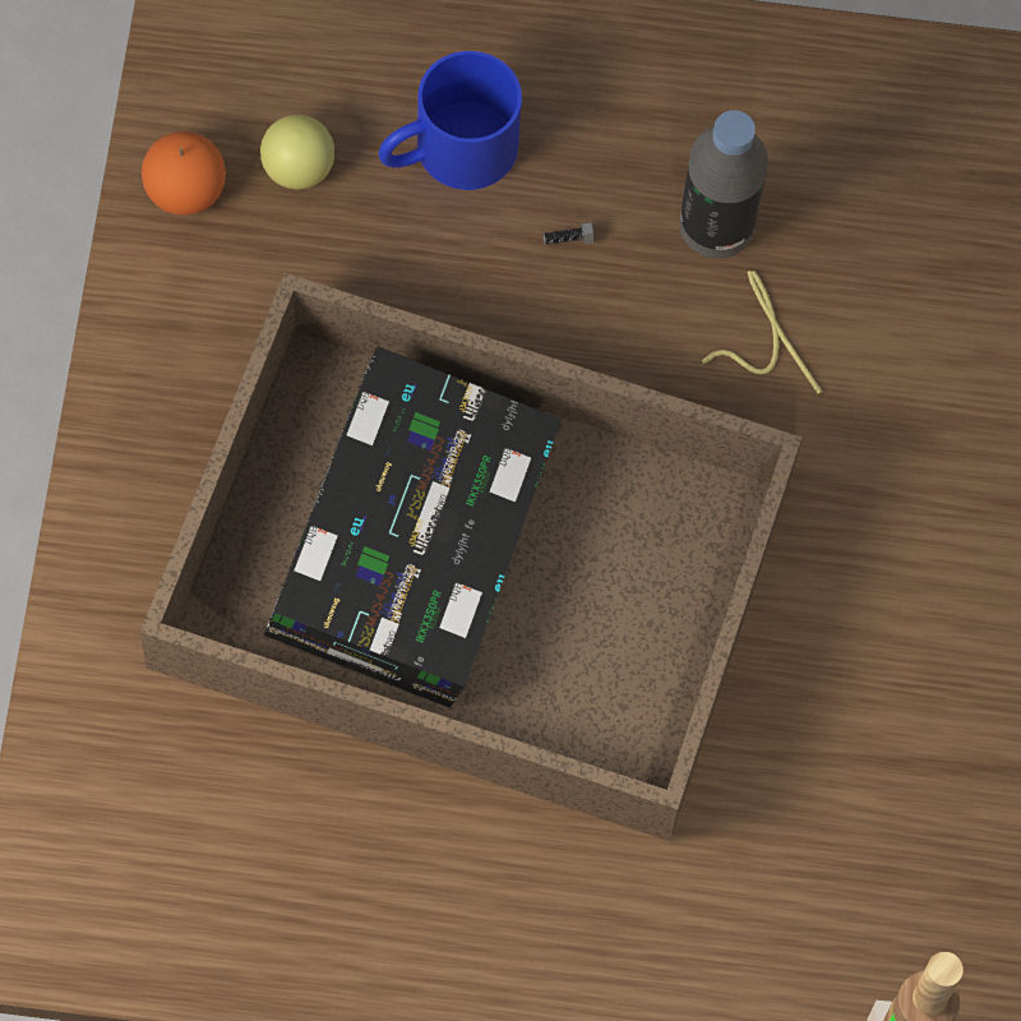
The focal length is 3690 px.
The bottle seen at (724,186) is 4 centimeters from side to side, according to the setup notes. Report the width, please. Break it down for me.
Physical size = 4.0 cm, as given
Answer: 4.0 cm
